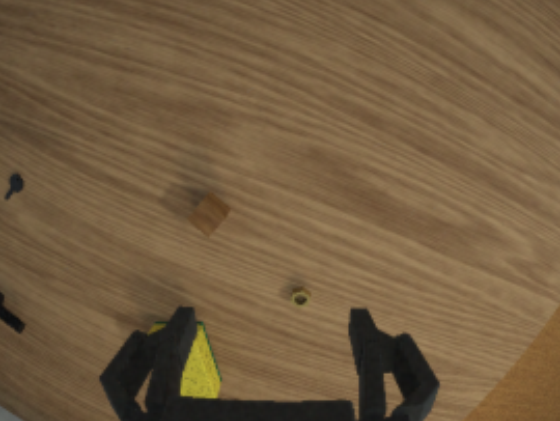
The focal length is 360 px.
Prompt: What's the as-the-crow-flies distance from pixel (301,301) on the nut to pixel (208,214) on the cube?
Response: I'd say 13.8 cm.

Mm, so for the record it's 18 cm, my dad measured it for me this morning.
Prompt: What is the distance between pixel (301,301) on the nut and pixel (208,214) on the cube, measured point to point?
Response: No need to estimate: it's 18 cm.

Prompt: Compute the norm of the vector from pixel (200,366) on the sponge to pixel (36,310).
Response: 34.8 cm

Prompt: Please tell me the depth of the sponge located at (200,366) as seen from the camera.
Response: Depth: 49.6 cm.

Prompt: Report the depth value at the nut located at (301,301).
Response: The depth is 49.3 cm.

